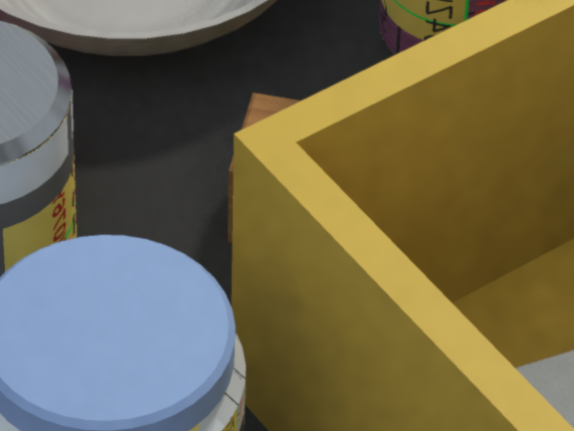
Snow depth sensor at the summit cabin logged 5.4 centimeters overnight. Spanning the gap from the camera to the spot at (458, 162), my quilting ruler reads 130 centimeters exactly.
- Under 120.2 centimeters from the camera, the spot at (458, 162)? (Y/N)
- N.
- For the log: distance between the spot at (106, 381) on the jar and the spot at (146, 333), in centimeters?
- It comes to 2.5 centimeters.
